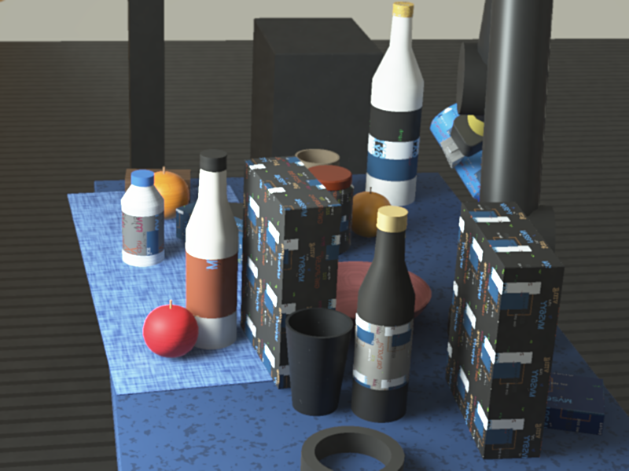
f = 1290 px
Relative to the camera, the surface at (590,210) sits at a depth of 4.31 m.
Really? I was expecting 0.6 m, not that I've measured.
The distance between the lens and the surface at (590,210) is 4.31 m.
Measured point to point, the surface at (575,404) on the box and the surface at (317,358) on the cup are 0.28 m apart.
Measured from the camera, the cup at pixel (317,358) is 1.34 m away.
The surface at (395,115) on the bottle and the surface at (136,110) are 1.97 m apart.
